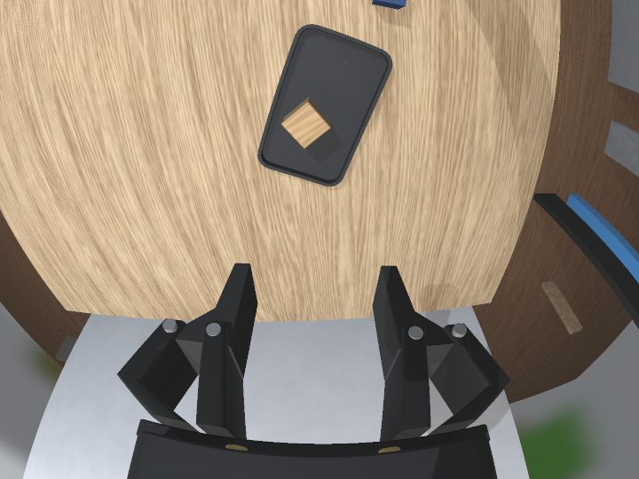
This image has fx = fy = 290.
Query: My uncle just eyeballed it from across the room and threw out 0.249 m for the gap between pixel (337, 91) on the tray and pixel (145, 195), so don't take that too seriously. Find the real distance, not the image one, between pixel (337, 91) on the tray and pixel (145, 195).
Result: around 0.325 m
